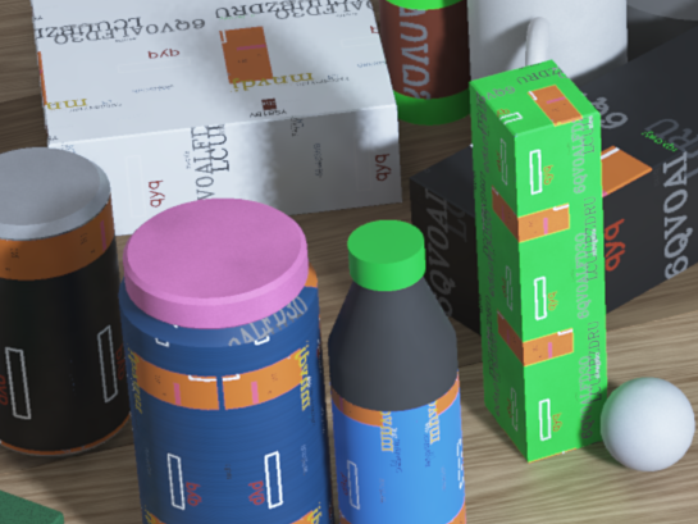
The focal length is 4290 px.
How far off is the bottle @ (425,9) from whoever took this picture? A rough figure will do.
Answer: 2 m.
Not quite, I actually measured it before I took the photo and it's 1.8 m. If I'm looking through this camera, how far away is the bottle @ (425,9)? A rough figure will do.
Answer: 1.8 m.
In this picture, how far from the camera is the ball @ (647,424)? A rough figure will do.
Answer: 1.6 m.
